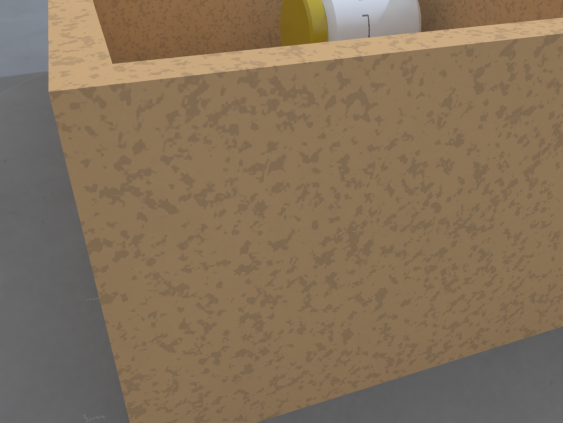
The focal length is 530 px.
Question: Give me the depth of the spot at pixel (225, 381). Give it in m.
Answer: 0.162 meters

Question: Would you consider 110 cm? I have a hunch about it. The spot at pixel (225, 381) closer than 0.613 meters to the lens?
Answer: Yep

